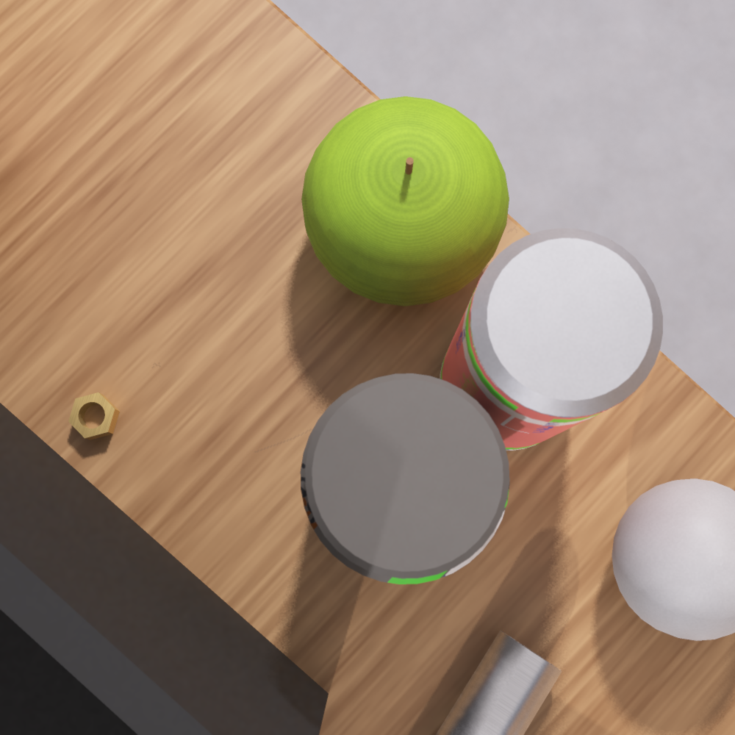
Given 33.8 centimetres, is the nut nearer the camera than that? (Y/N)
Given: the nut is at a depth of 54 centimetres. N
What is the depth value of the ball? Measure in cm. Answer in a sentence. That's 46.6 centimetres.
